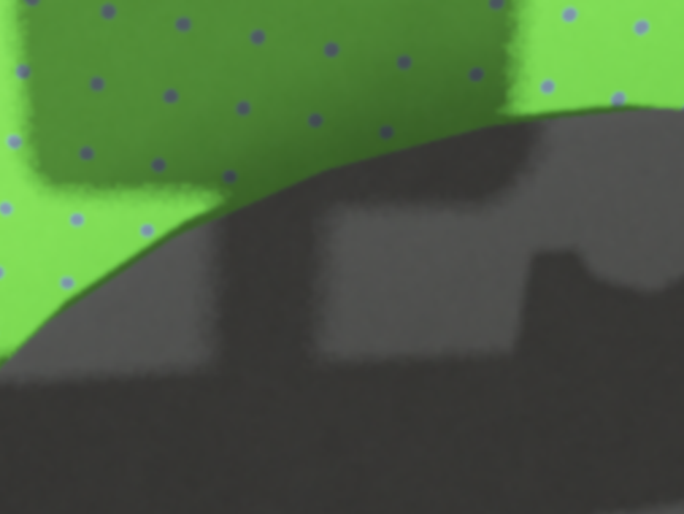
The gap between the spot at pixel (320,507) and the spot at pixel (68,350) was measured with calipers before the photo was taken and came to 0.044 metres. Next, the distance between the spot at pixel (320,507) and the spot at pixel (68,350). The stated value is 0.044 metres.
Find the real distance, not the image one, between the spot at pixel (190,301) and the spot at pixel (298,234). I get 0.015 metres.
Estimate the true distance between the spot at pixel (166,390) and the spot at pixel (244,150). 0.03 metres
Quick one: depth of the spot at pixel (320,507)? The camera is 0.154 metres from the spot at pixel (320,507).
